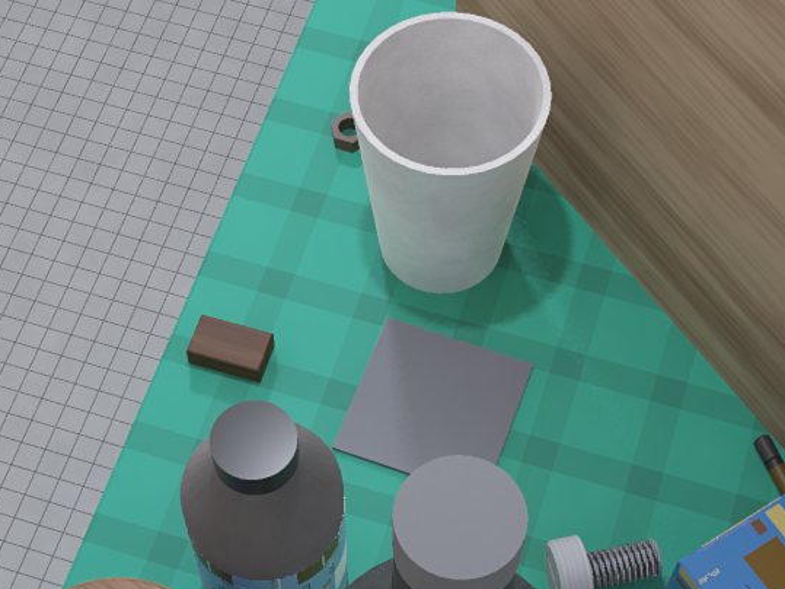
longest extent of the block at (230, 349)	4 centimetres
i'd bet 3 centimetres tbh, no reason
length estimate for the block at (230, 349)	4 centimetres
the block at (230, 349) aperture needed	2 centimetres
